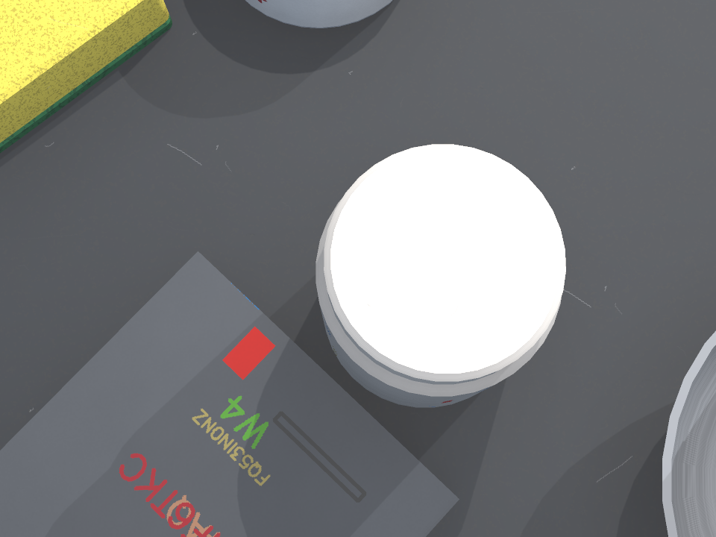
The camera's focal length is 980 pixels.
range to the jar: 277 mm
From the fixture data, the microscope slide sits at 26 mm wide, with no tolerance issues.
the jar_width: 74 mm
